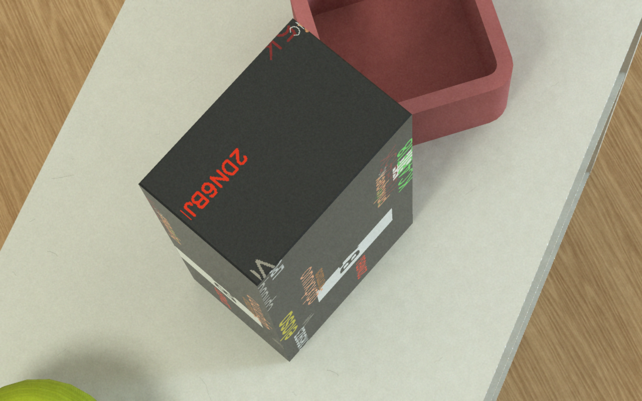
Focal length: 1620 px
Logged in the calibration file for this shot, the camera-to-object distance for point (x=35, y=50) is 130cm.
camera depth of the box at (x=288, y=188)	61cm
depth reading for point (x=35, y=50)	130cm
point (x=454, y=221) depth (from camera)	77cm
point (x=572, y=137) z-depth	78cm
